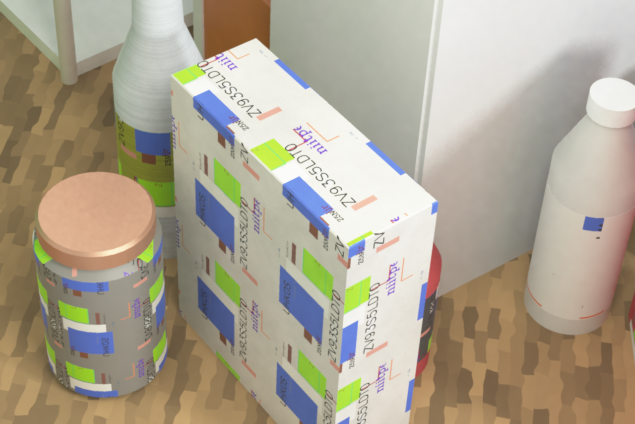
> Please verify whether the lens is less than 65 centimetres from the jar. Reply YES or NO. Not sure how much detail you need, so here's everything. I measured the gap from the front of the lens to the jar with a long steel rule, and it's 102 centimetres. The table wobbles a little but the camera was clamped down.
NO
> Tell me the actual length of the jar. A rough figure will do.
approximately 17 centimetres
